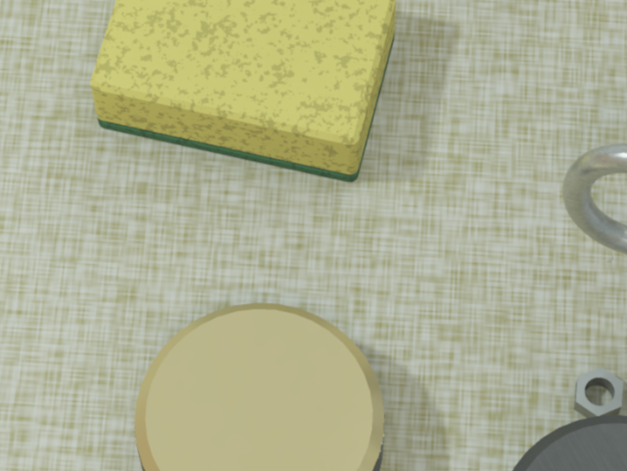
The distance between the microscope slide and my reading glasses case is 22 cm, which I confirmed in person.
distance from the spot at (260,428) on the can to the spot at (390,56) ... 17.1 cm
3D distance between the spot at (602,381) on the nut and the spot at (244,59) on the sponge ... 17.3 cm
